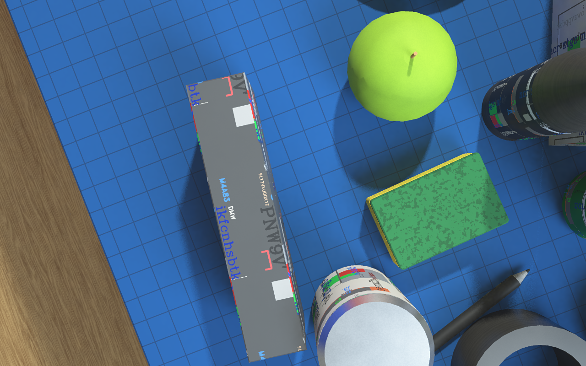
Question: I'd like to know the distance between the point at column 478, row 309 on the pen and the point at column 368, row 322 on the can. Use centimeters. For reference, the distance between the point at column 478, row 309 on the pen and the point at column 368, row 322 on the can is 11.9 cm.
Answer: 11.9 cm

